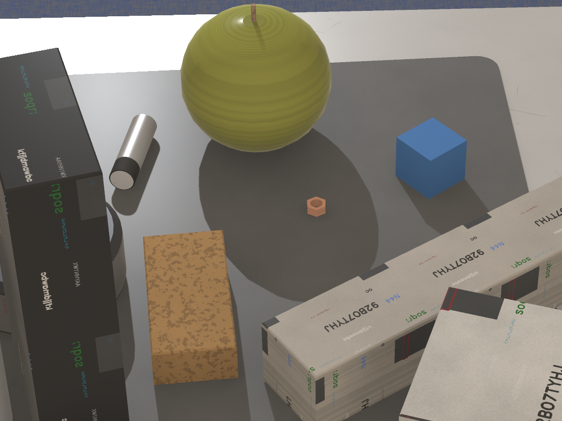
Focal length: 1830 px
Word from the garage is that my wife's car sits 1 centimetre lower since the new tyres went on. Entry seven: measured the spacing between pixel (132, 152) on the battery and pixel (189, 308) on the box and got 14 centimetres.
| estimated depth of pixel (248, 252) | 97 centimetres |
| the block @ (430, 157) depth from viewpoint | 98 centimetres |
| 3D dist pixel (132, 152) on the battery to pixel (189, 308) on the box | 14 centimetres |
